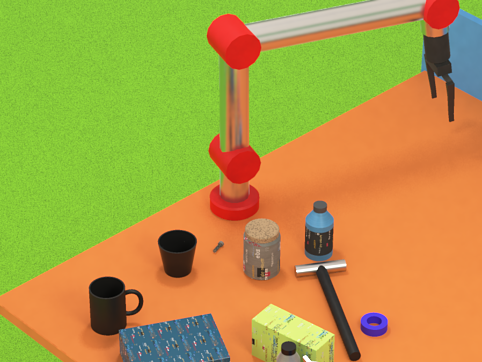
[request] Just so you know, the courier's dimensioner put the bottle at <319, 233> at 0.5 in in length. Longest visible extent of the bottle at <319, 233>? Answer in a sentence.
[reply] That 0.5 in doesn't fit this picture. I'd estimate 0.5 feet.
